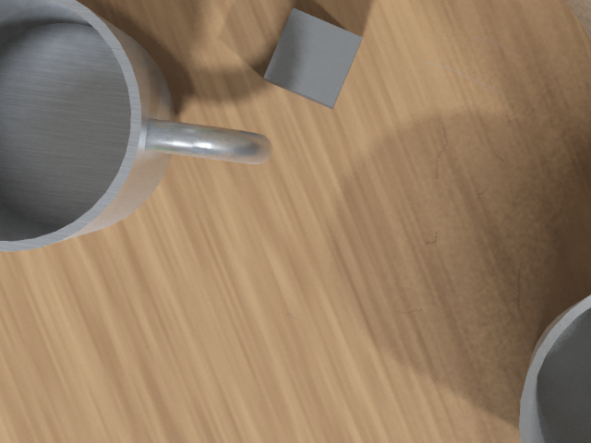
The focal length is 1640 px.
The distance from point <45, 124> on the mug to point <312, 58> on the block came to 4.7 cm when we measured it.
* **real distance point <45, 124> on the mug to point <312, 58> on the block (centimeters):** 4.7
